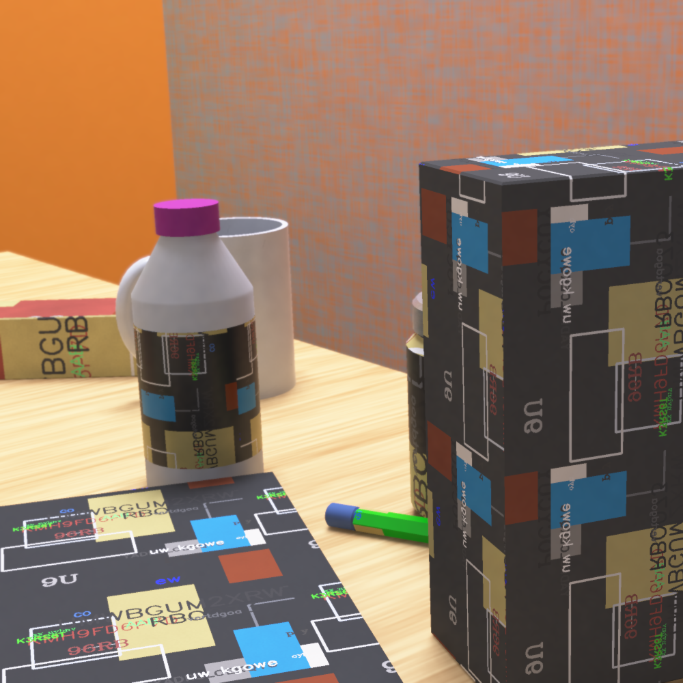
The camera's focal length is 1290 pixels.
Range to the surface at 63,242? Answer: Relative to the camera, the surface at 63,242 sits at a depth of 3016 millimeters.
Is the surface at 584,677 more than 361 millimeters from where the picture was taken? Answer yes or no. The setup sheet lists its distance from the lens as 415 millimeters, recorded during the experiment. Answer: yes
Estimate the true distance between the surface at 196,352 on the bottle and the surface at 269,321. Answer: Between the surface at 196,352 on the bottle and the surface at 269,321, the distance is 165 millimeters.
